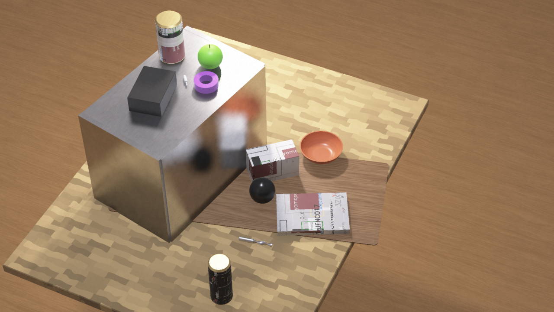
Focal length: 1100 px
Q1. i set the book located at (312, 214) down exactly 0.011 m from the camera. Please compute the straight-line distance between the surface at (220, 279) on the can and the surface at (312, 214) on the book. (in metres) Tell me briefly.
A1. 0.35 m or so.

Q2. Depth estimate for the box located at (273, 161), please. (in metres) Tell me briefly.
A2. Somewhere near 2.8 m.

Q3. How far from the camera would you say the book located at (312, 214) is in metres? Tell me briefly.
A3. That 0.011 m doesn't fit this picture. I'd estimate 2.75 m.

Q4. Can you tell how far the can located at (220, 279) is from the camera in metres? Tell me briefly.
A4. That's 2.51 m.

